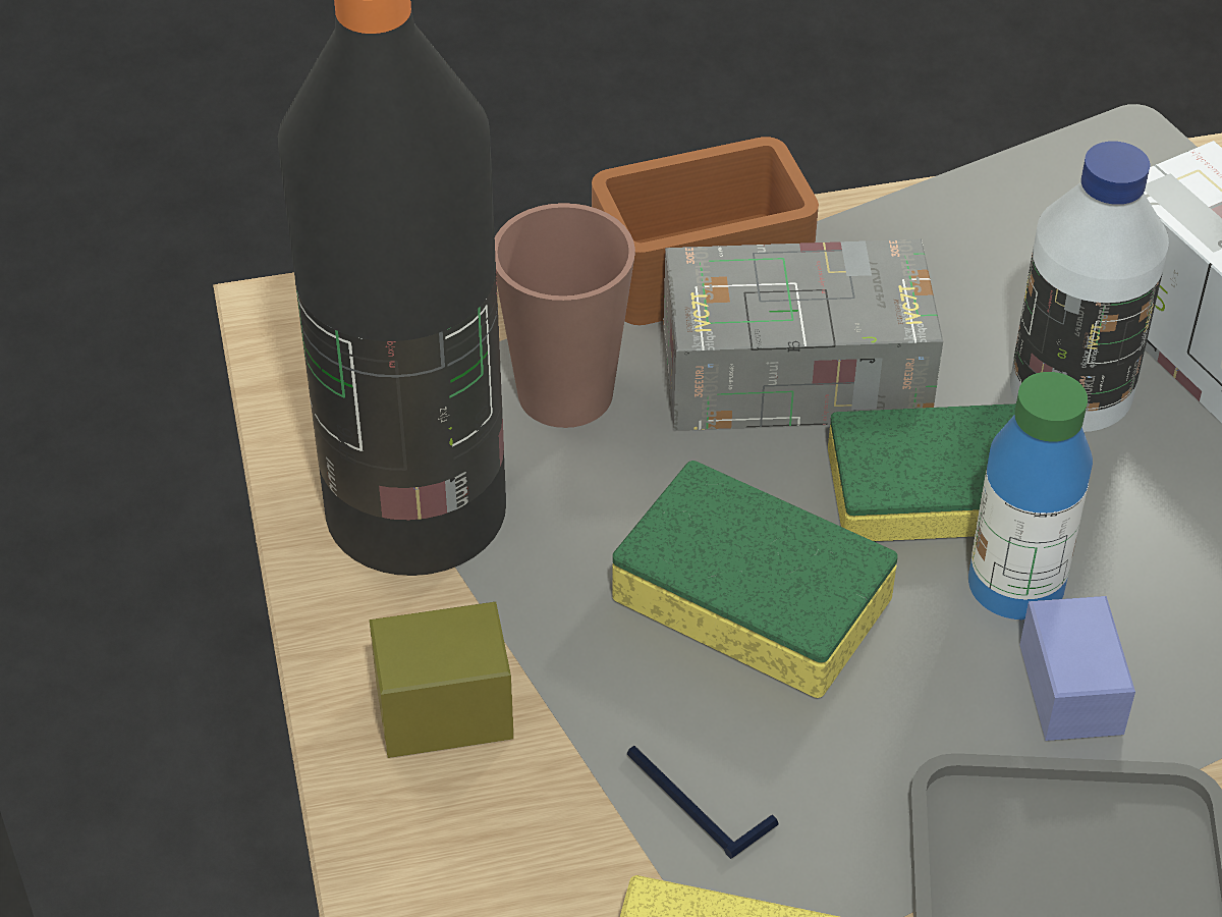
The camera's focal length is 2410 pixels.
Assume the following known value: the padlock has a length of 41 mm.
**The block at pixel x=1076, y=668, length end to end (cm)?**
6.3 centimeters

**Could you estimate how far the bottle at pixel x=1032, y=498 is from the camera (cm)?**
106.4 centimeters

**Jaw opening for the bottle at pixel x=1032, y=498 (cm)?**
4.4 centimeters

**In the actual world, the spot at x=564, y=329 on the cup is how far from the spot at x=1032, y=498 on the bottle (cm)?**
23.7 centimeters

